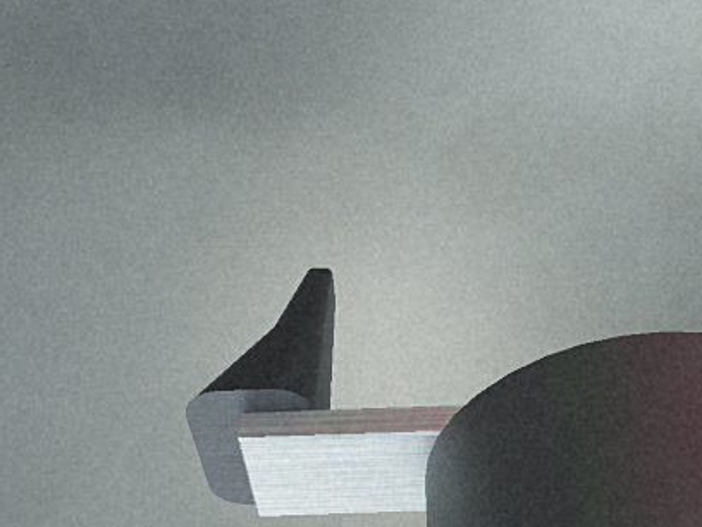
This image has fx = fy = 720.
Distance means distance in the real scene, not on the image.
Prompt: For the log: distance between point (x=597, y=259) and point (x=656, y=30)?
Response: 0.08 m

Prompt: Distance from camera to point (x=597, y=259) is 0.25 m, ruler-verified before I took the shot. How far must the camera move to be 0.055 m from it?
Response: 0.195 m

